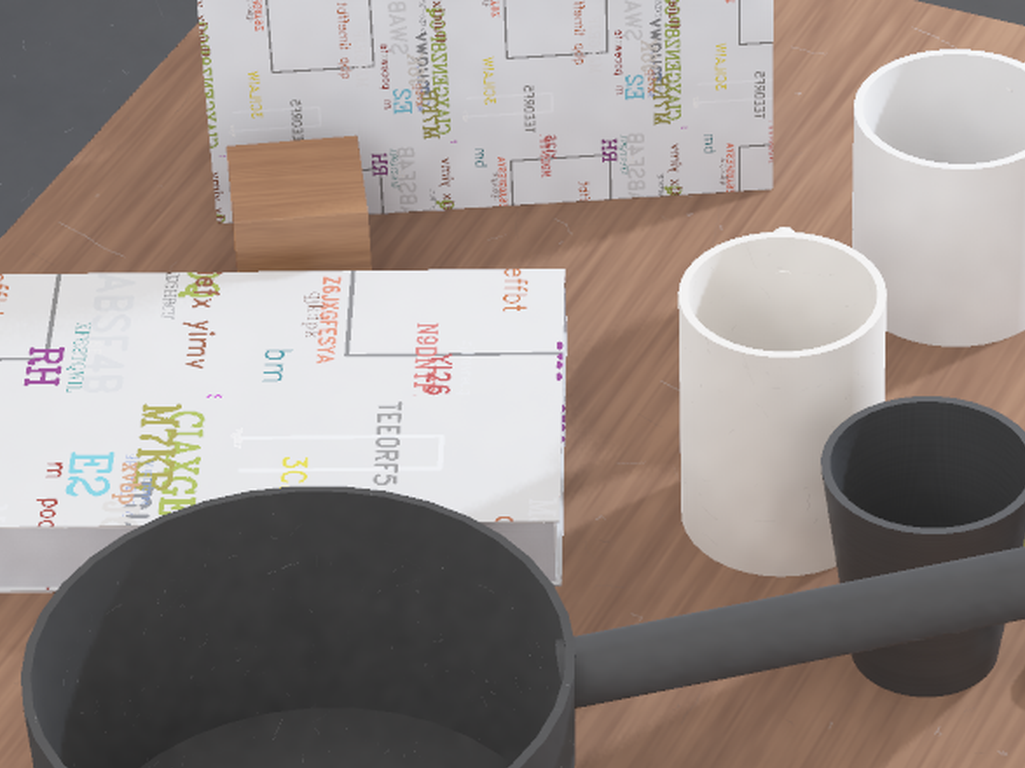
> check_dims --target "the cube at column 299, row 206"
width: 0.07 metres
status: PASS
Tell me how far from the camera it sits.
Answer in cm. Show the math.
Actual size = 7.0 cm (as stated)
Edge pixels: (233, 213), (365, 202)
Size in the image = sqrt((365 - 233)^2 + (213 - 202)^2) = 132 px
Focal length ≈ 4710 px
Depth = focal length * actual size / size in the image = 4710 * 7.0 / 132 = 249.8 cm
